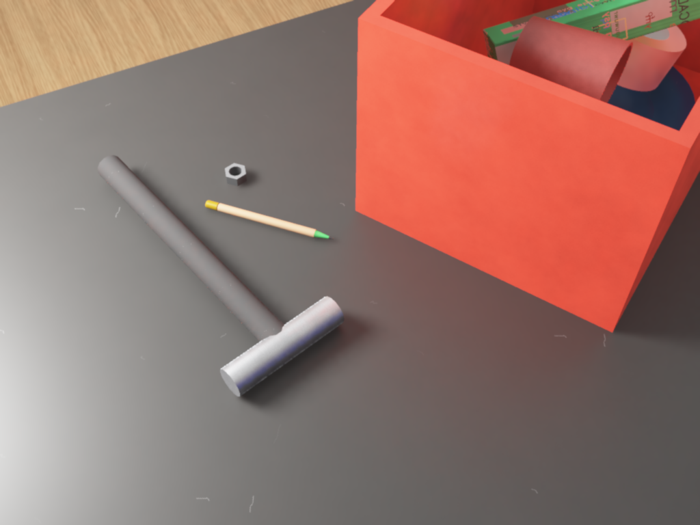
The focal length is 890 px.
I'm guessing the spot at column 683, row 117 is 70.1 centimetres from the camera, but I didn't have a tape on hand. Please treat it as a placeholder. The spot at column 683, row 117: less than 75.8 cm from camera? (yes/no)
No

